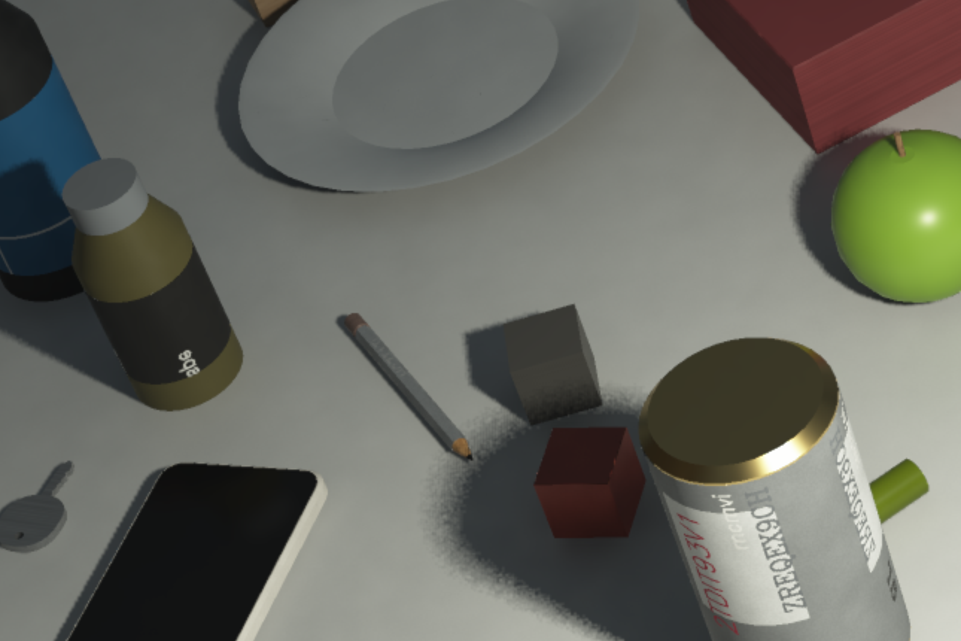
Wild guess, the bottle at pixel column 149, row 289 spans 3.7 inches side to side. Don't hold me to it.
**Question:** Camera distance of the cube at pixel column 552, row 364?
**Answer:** 50.6 inches

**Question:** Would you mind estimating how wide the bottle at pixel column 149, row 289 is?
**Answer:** 1.8 inches

